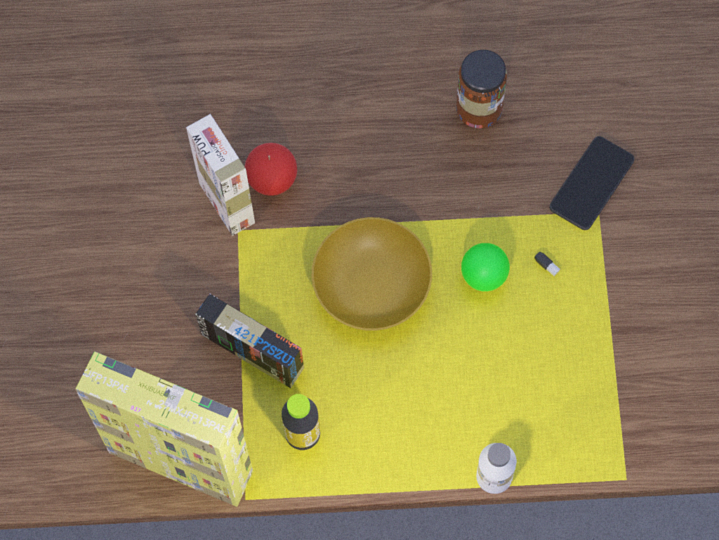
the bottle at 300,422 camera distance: 8.2 feet
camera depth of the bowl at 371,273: 8.8 feet
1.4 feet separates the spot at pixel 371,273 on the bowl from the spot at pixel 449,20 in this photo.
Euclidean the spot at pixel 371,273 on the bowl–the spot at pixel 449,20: 1.4 feet
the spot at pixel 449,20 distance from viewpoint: 9.2 feet
